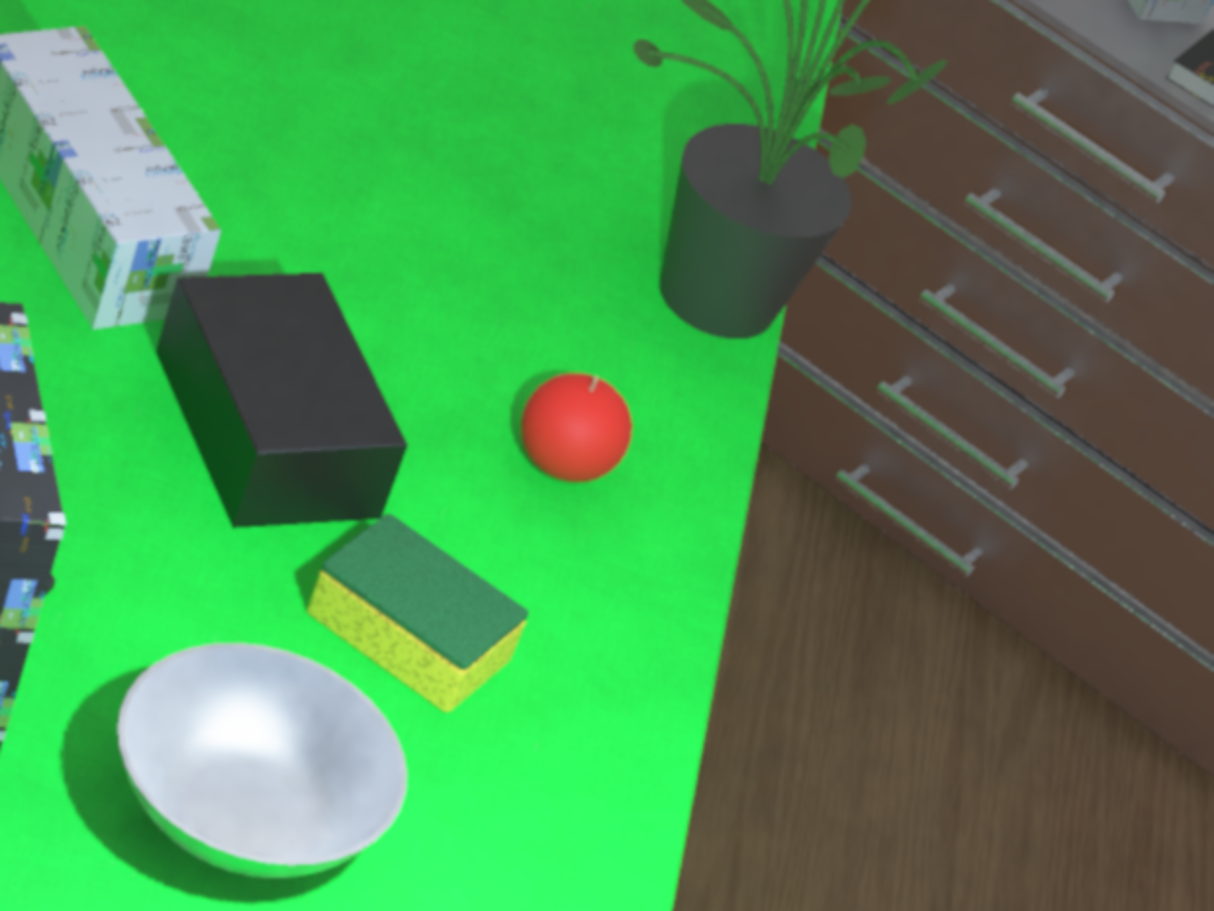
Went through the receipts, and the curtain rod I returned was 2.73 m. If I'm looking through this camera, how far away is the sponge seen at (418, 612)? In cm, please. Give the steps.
Physical size ≈ 11.0 cm
Edge pixels: (336, 553), (498, 669)
Size in pixels = √((498 − 336)² + (669 − 553)²) = 199 px
Focal length ≈ 3830 px
Depth = focal length × physical size ÷ size in pixels = 3830 × 11.0 ÷ 199 = 211.7 cm
